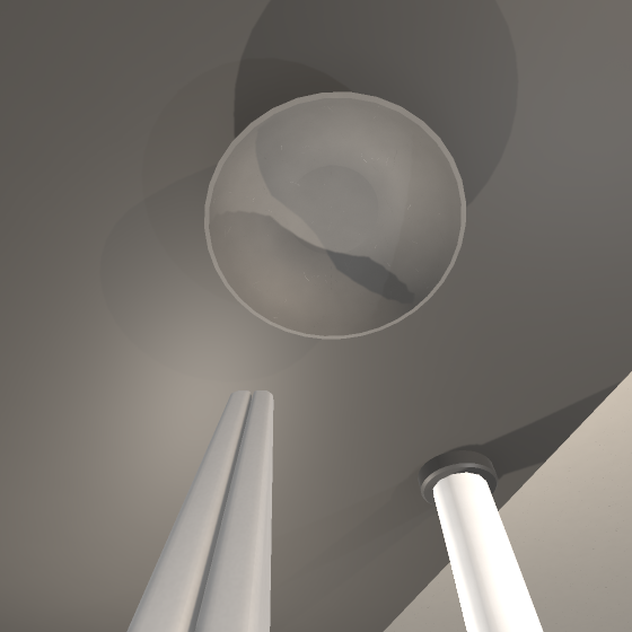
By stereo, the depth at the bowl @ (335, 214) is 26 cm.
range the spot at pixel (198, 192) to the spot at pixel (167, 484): 30.3 cm
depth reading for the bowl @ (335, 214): 26 cm
